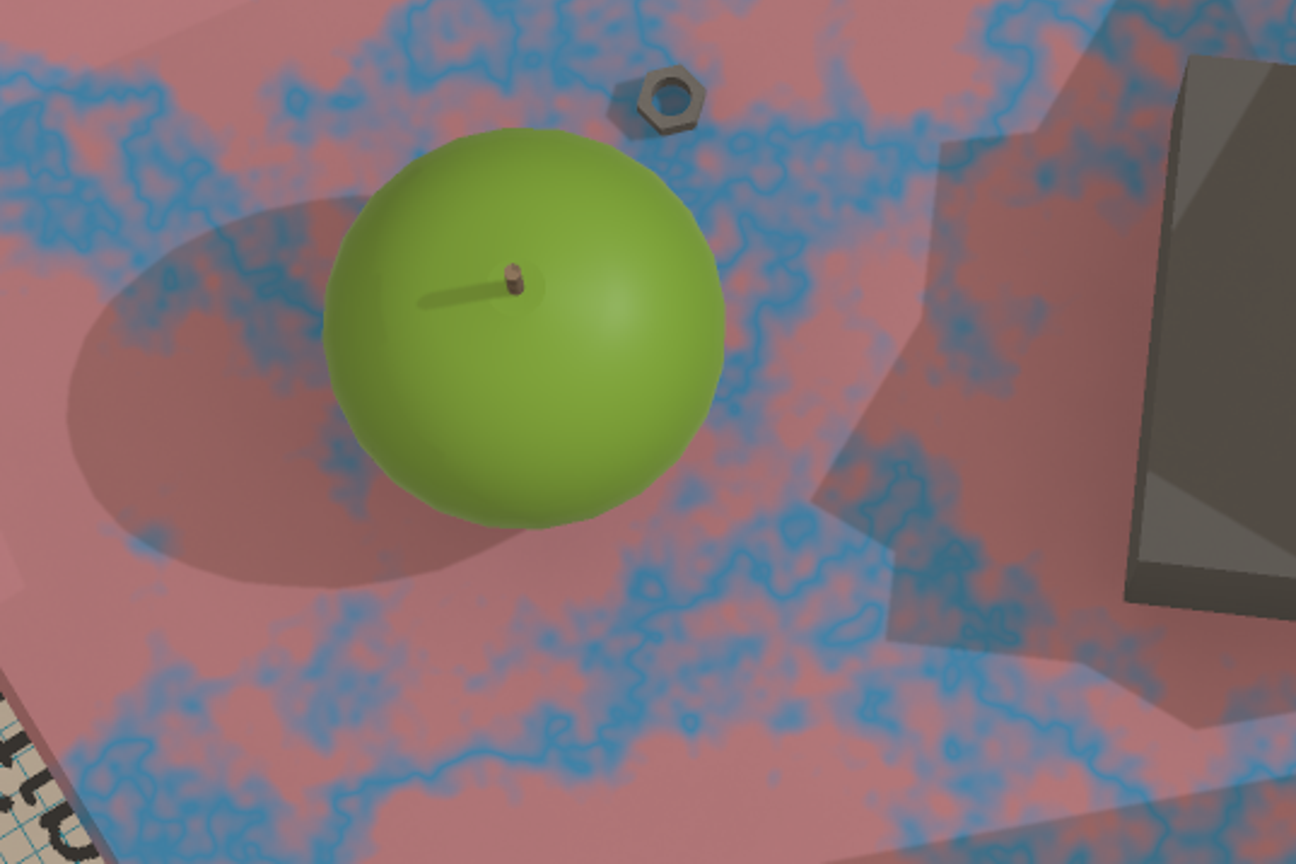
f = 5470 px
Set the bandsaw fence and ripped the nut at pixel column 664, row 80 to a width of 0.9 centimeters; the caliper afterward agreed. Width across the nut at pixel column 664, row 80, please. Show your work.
Real size = 0.9 cm (your figure)
Answer: 0.9 cm
